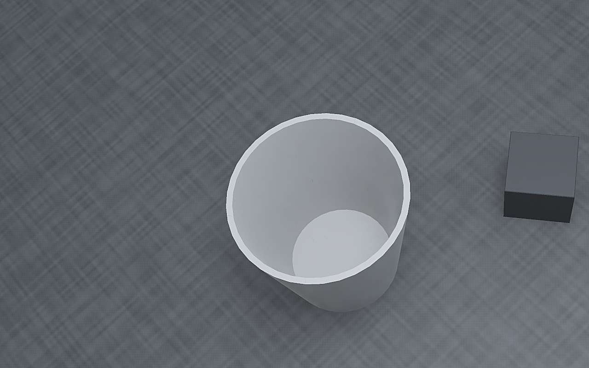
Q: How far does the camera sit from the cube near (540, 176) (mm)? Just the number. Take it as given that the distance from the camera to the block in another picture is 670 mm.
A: 473
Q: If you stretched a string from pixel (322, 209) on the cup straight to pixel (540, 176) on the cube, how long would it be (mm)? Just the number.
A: 120
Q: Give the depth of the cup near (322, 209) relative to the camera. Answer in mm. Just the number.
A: 516
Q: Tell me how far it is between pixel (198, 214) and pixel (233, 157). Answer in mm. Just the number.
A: 40
